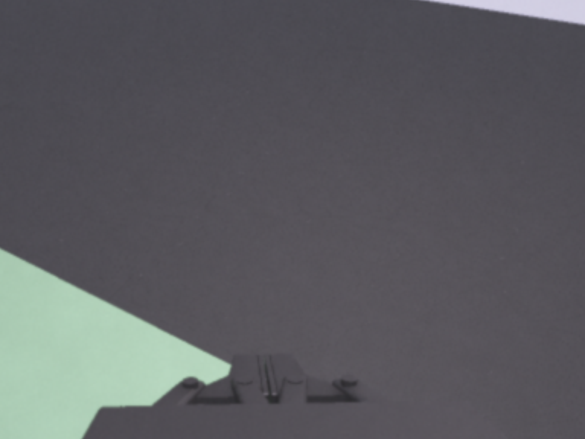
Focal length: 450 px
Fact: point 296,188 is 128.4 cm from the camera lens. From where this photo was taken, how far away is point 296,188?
128.4 cm
